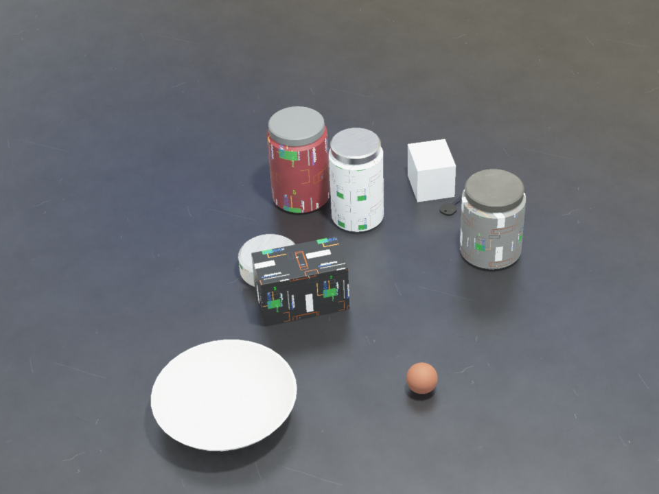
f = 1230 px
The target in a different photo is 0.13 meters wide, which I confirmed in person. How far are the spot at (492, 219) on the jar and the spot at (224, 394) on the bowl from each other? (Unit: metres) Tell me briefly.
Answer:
About 0.43 meters, straight-line.
